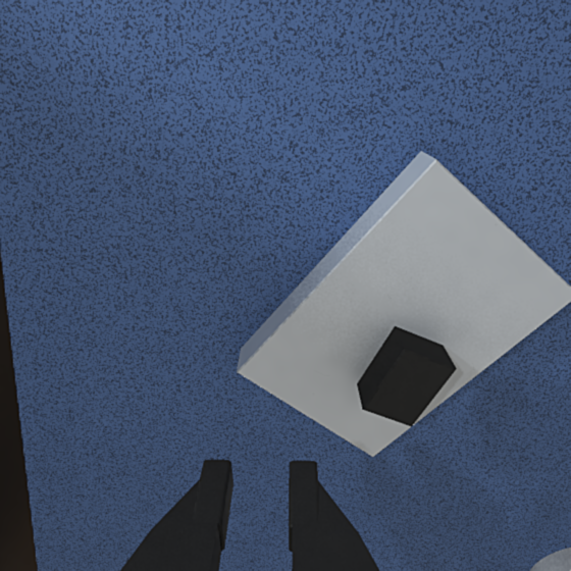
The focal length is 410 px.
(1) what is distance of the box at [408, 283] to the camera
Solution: 22.8 centimetres.
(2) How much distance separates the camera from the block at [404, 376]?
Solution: 22.6 centimetres.
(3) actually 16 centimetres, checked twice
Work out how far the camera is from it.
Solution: 16 centimetres.
